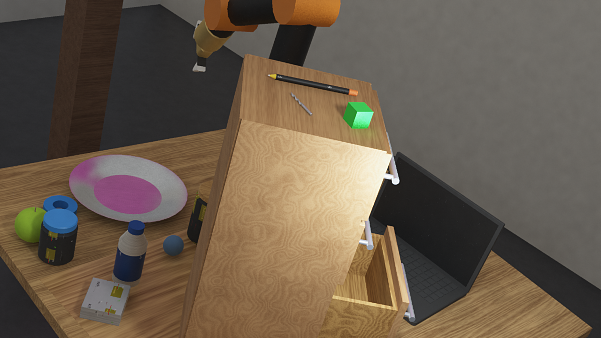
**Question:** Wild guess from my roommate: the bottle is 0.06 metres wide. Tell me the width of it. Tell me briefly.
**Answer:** The bottle measures 0.05 metres across.

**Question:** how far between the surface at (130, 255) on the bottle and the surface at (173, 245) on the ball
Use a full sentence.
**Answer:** Between the surface at (130, 255) on the bottle and the surface at (173, 245) on the ball, the distance is 0.15 metres.

